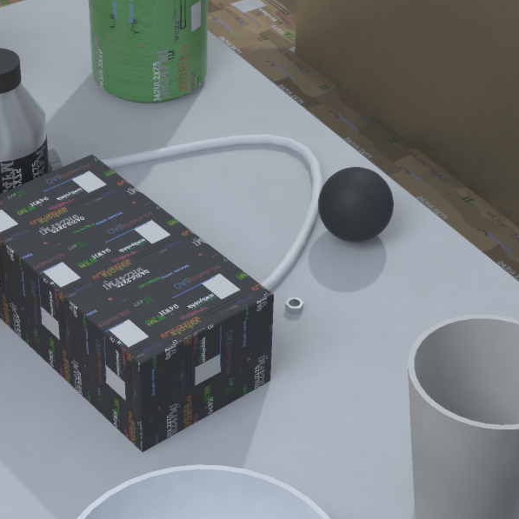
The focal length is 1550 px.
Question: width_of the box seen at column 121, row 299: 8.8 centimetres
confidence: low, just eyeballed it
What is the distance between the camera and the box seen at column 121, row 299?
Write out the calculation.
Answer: Actual size ~ 10.9 cm
Edge pixels: (50, 365), (183, 225)
Size in the image = sqrt((183 - 50)**2 + (365 - 225)**2) = 193 px
Distance = focal length * actual size / size in the image = 1550 * 10.9 / 193 = 87.5 cm
